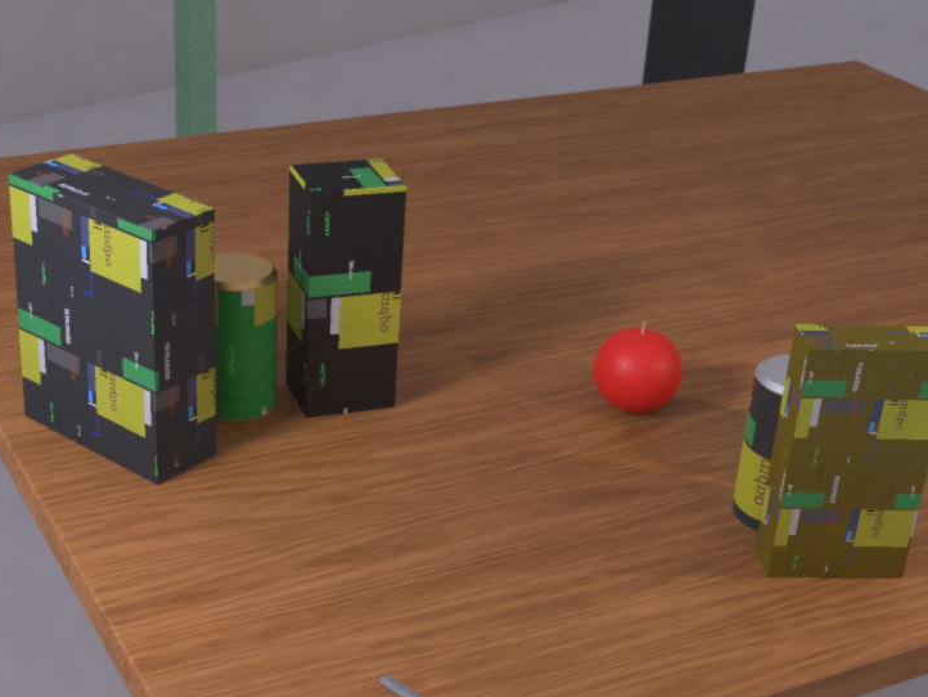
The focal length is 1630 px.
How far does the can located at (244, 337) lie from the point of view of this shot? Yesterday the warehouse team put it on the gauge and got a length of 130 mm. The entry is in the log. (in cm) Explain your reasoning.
Real size = 13.0 cm, as given
Opposite edges: (246, 253), (246, 422)
Size in pixels = 422 - 253 = 169 px
Depth = focal length * real size / size in pixels = 1630 * 13.0 / 169 = 125.4 cm
